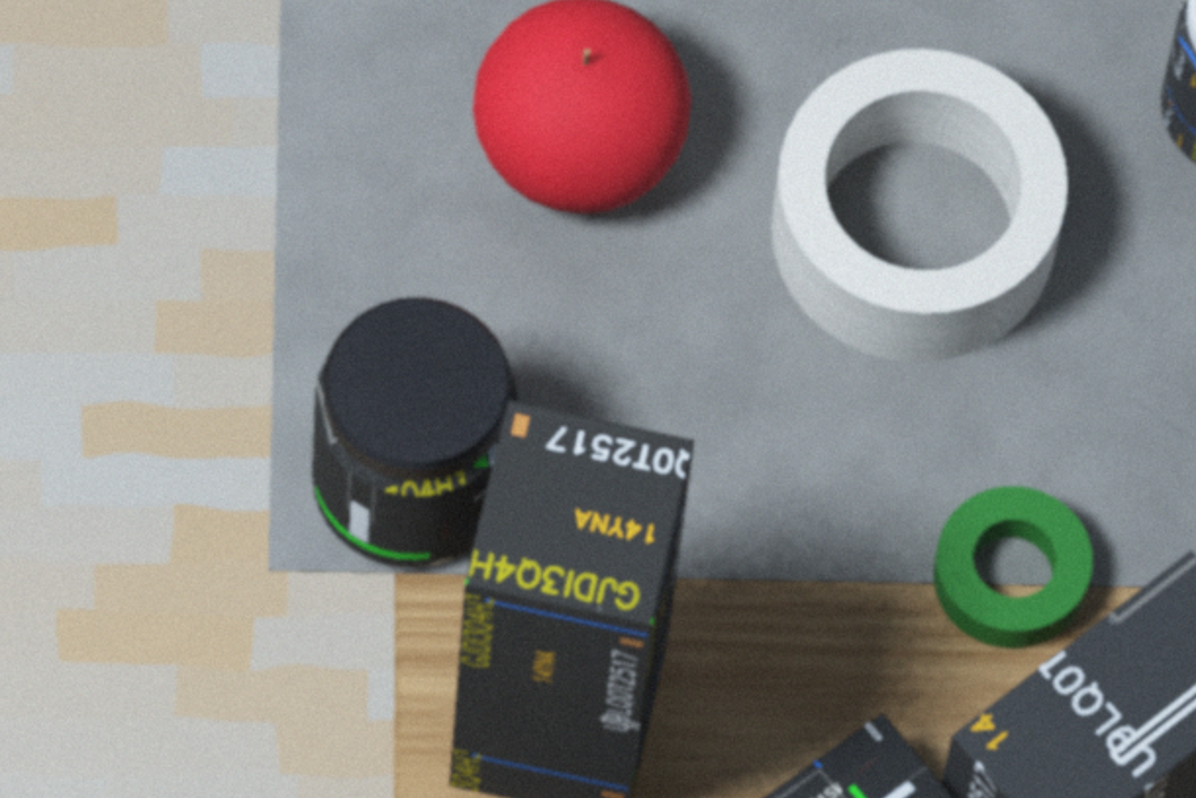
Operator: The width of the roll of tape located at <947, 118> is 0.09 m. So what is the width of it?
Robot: The roll of tape located at <947, 118> measures 0.09 m across.
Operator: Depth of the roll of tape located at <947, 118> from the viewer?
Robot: The z-distance from the camera to the roll of tape located at <947, 118> is 3.01 m.
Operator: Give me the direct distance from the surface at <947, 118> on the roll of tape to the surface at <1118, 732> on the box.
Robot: The Euclidean distance from the surface at <947, 118> on the roll of tape to the surface at <1118, 732> on the box measures 0.23 m.
